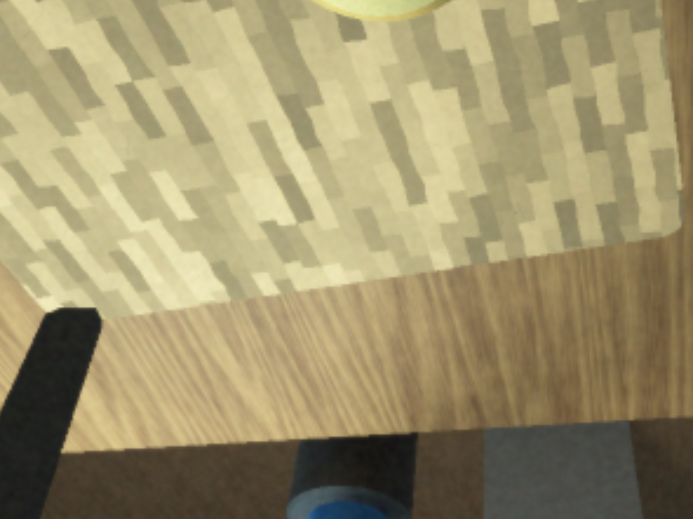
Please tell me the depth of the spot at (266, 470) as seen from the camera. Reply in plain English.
214.1 centimeters from the camera.
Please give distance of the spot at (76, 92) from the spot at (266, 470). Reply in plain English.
~183.3 centimeters
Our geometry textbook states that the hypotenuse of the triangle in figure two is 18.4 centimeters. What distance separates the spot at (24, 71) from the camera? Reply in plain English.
Depth: 39.4 centimeters.
